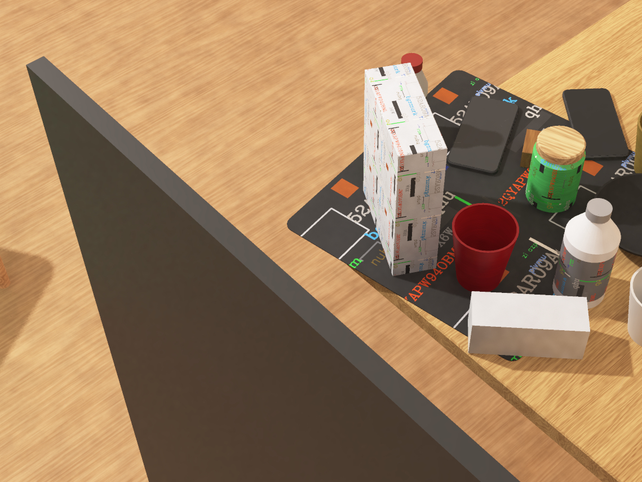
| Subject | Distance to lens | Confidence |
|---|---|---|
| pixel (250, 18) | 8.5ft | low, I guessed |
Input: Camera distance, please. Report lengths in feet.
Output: 9.5
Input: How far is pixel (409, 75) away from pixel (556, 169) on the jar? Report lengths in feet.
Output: 0.8
